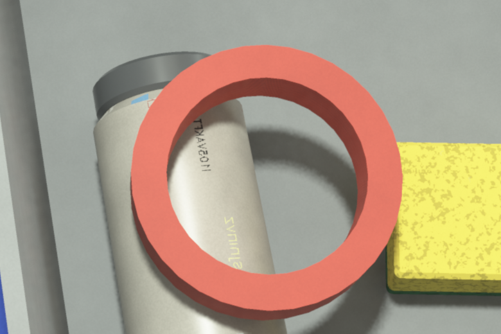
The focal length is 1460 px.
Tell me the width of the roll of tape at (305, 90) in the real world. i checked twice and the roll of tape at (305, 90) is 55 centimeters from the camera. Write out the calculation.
Depth = 55.0 cm (your figure)
Opposite edges: (165, 86), (361, 275)
Apparent size = sqrt((361 - 165)^2 + (275 - 86)^2) = 272 px
Physical size = depth * apparent size / focal length = 55.0 * 272 / 1460 = 10.2 cm
